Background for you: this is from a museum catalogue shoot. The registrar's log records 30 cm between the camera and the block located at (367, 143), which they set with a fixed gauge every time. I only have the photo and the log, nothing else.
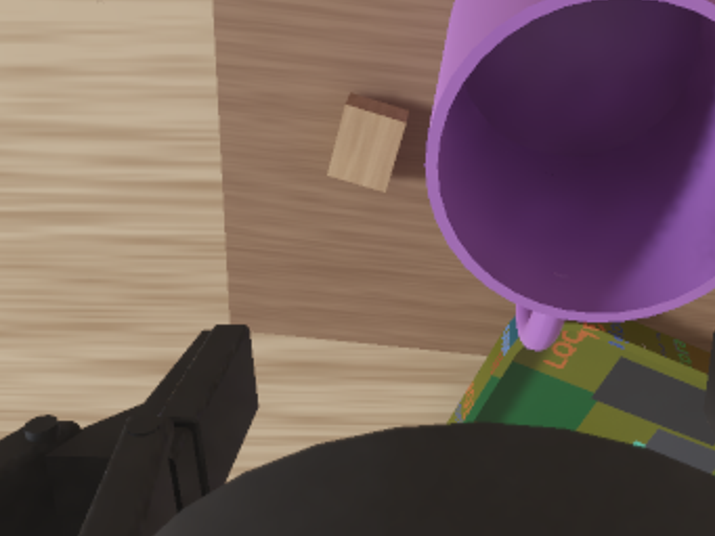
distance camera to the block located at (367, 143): 30 cm
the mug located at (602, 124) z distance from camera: 29 cm
